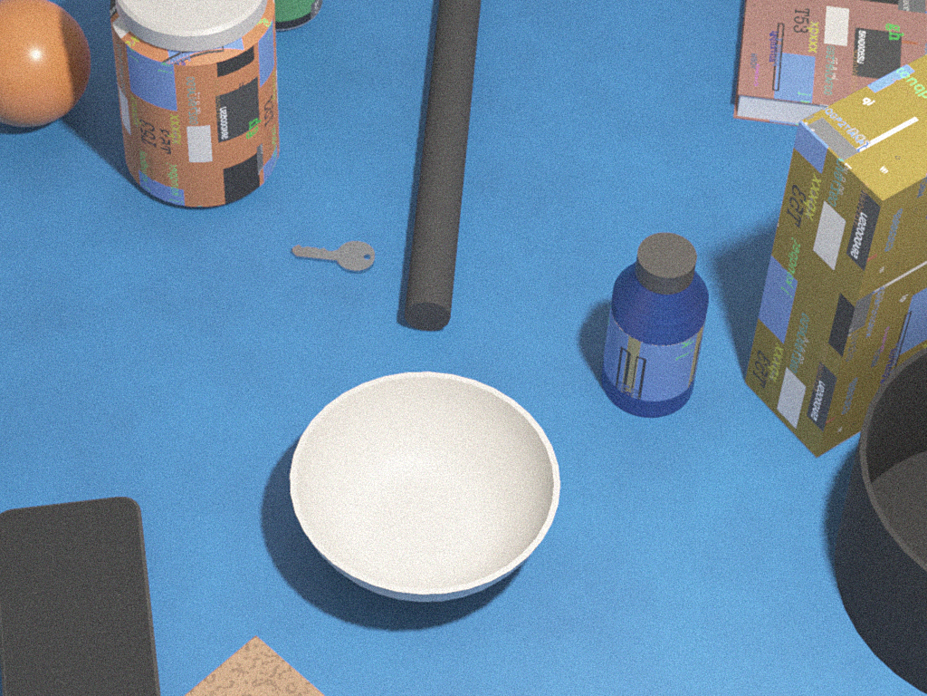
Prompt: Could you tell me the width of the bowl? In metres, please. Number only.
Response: 0.13

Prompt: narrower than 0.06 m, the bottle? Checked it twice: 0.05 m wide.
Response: Yes.

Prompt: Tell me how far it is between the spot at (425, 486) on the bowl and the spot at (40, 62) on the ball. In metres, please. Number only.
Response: 0.34

